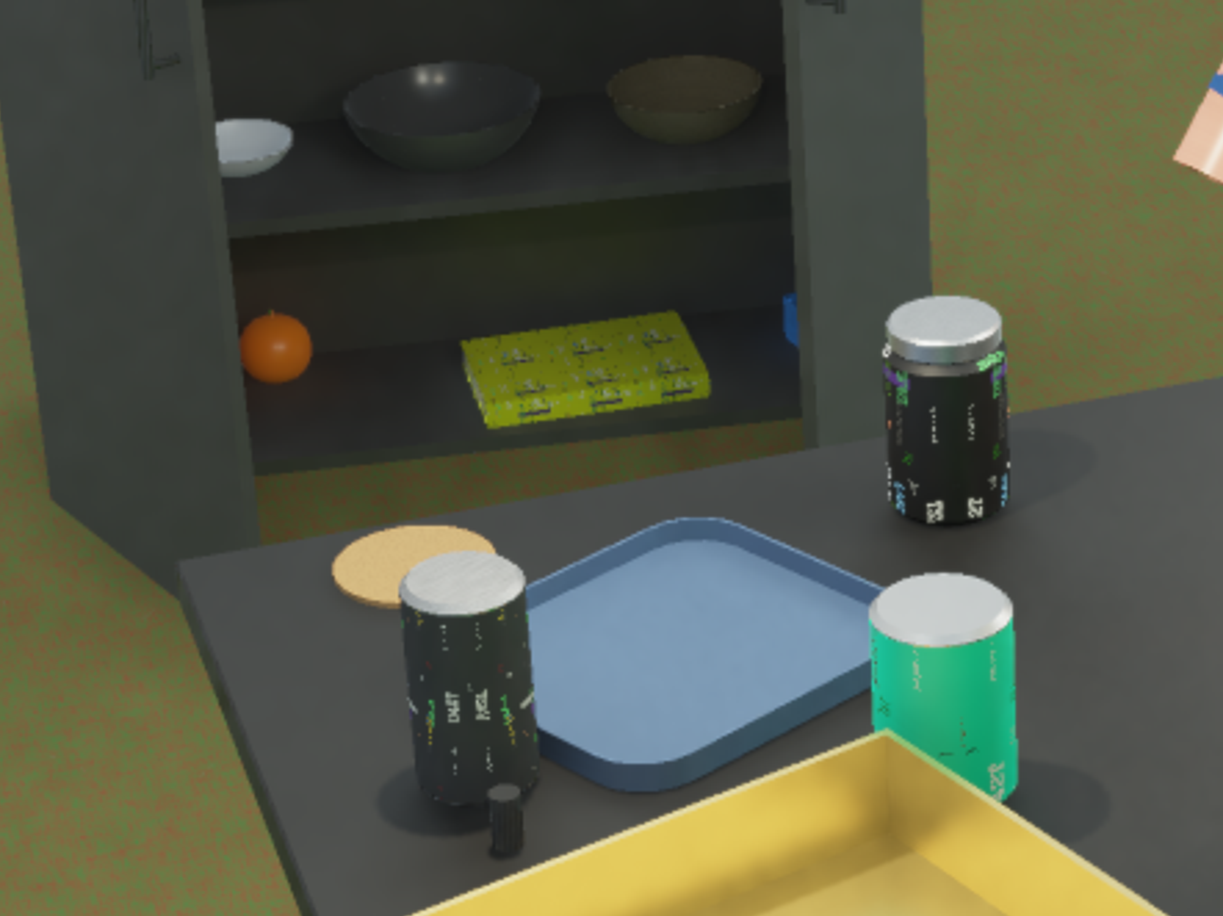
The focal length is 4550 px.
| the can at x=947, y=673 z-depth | 7.6 ft |
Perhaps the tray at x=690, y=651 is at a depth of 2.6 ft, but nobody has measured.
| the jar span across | 0.2 ft |
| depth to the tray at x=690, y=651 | 8.3 ft |
